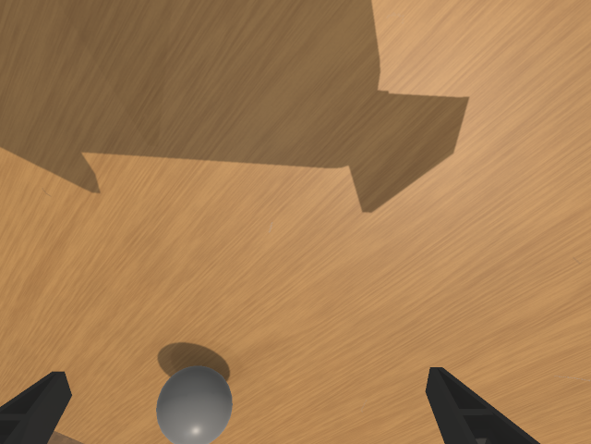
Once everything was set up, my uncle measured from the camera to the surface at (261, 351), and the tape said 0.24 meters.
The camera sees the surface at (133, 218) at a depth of 0.19 meters.
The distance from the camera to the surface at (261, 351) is 0.24 meters.
